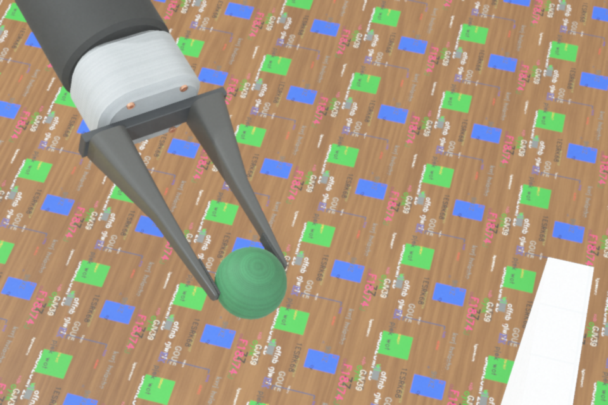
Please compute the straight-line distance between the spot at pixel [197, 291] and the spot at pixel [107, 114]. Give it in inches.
45.4 inches
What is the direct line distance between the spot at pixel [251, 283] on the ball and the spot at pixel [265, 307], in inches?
0.7 inches
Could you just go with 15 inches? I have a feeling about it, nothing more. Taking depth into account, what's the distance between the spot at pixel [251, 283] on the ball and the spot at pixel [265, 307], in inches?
0.7 inches
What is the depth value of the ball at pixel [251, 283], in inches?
24.9 inches
